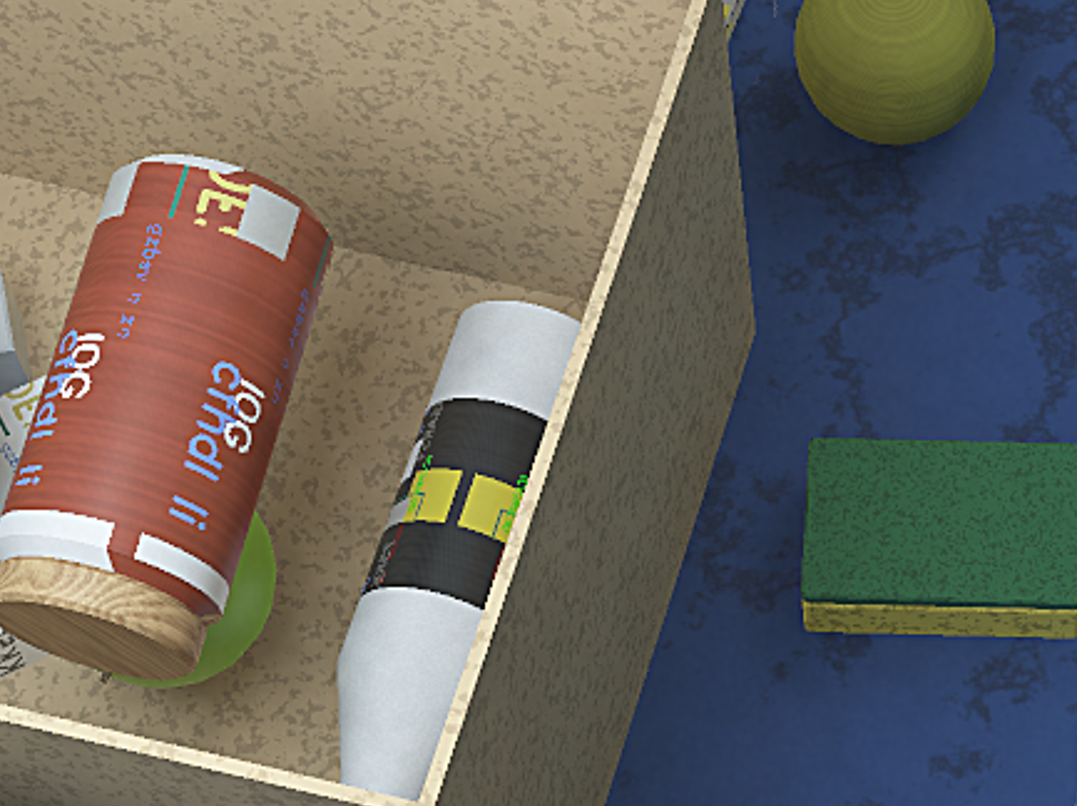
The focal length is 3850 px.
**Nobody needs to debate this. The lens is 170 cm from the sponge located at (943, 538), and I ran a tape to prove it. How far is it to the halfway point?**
85 cm

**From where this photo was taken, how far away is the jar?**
151.3 cm

